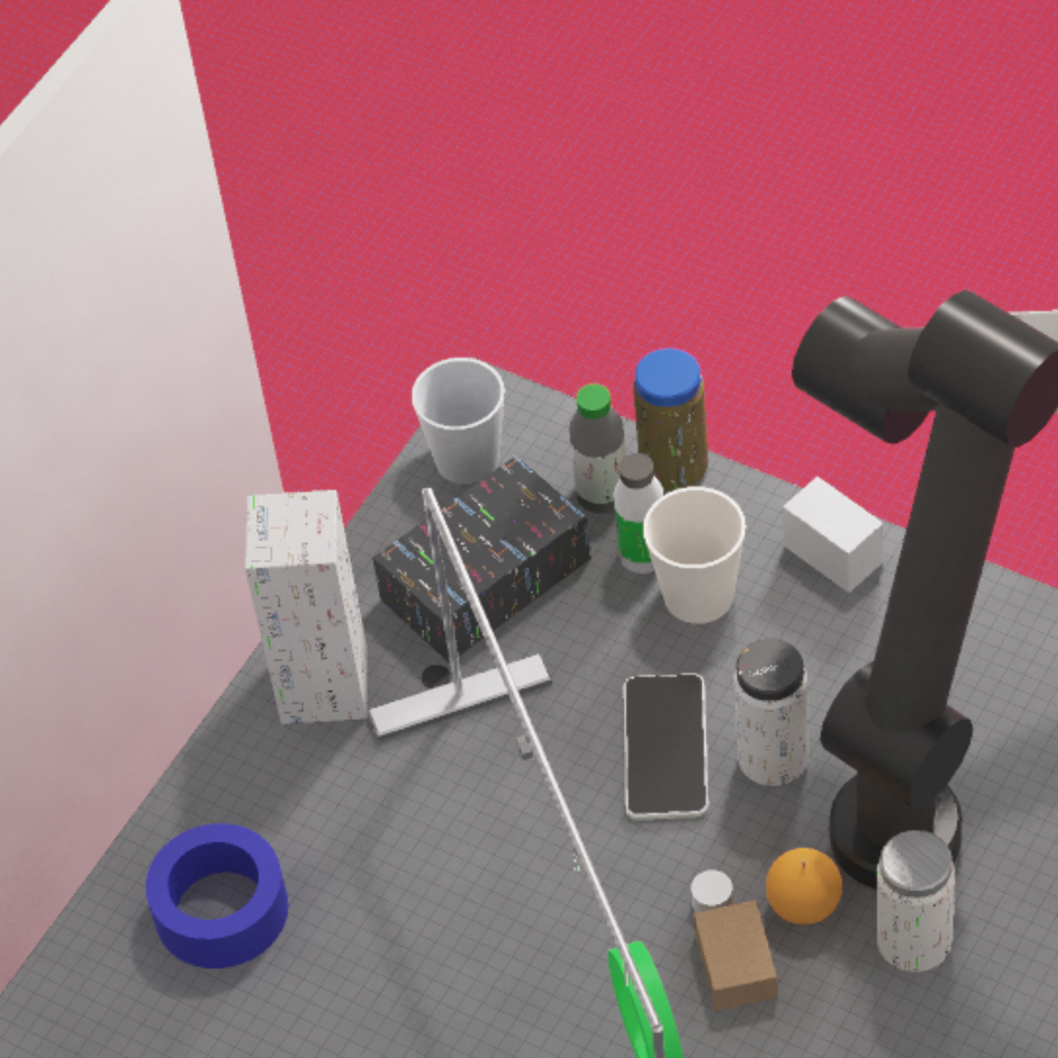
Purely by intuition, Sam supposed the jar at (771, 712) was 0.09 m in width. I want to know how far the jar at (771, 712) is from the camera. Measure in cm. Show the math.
Real size ≈ 5.9 cm
Opposite edges: (735, 713), (805, 710)
Size in pixels = √((805 - 735)² + (713 - 710)²) = 70 px
Focal length ≈ 3630 px
Depth = focal length · real size / size in pixels = 3630 · 5.9 / 70 = 306.0 cm
